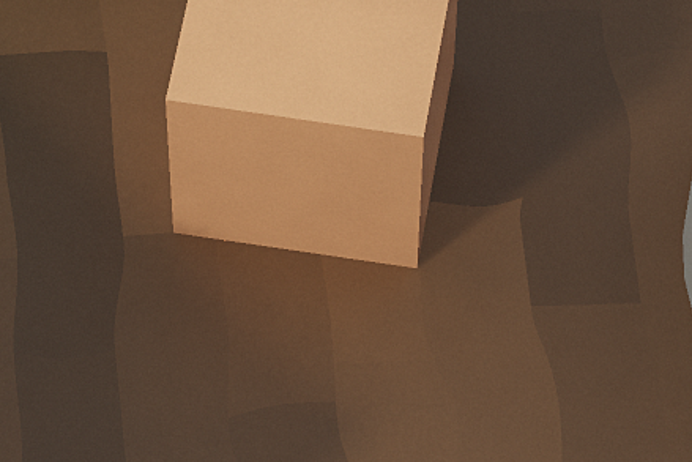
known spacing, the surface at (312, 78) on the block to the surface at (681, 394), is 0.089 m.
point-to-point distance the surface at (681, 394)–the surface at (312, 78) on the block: 0.089 m
